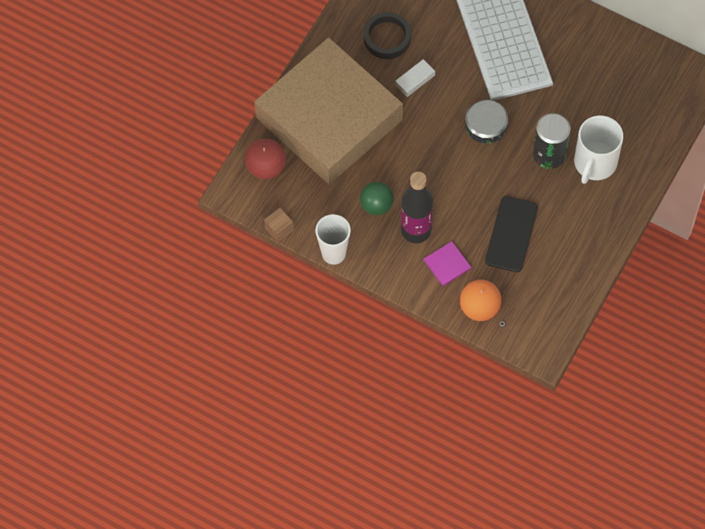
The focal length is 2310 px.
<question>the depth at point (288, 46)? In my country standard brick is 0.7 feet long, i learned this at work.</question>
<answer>18.7 feet from the camera.</answer>
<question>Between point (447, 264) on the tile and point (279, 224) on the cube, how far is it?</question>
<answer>Somewhere around 1.1 feet.</answer>
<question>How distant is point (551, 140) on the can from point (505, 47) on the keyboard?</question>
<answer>The distance is about 1 foot.</answer>
